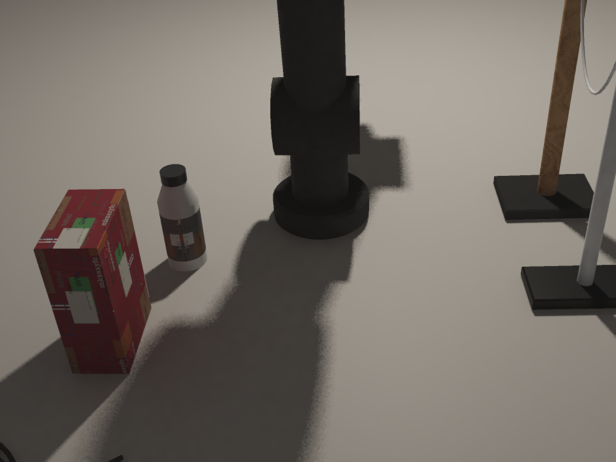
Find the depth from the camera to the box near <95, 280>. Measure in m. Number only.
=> 0.71
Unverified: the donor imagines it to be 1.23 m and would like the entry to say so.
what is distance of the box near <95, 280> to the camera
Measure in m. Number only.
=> 0.71
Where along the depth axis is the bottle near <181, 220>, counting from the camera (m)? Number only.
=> 0.88
